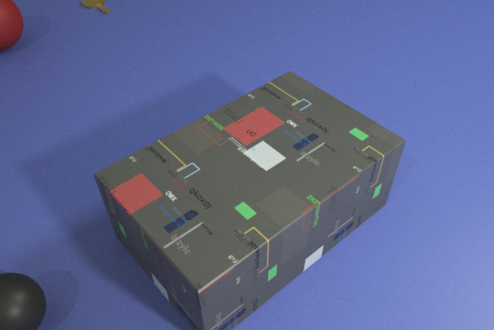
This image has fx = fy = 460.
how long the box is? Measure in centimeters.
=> 17.1cm
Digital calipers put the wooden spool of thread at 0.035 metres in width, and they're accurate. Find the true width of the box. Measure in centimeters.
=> 11.9cm
